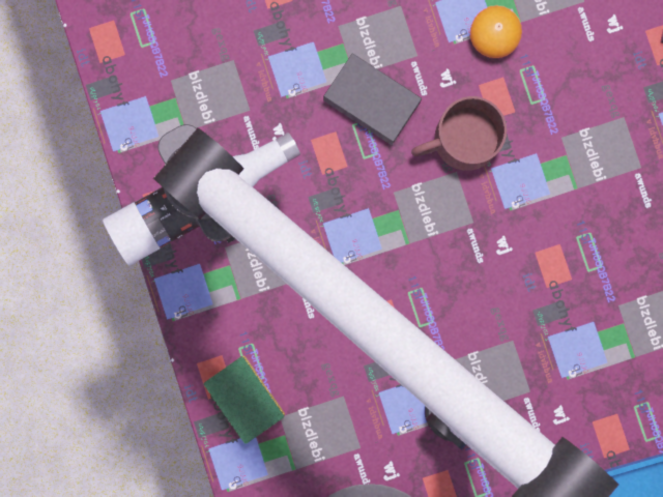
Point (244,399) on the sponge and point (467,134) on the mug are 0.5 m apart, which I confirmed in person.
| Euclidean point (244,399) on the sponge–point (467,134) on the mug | 0.5 m |
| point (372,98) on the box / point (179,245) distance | 0.4 m |
